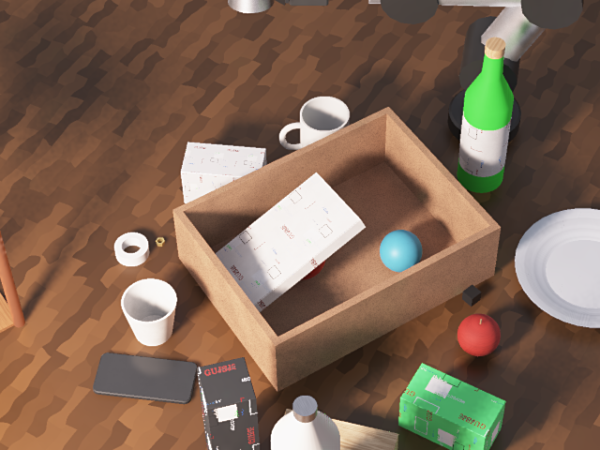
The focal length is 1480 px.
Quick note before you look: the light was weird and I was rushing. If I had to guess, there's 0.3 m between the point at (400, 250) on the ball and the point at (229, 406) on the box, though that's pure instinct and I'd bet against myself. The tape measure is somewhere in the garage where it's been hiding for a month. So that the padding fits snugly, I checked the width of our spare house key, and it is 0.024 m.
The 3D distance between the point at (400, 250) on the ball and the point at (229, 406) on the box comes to 0.5 m.
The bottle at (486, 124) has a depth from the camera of 2.3 m.
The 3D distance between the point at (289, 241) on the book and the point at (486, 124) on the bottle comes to 0.4 m.
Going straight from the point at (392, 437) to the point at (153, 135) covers 0.7 m.
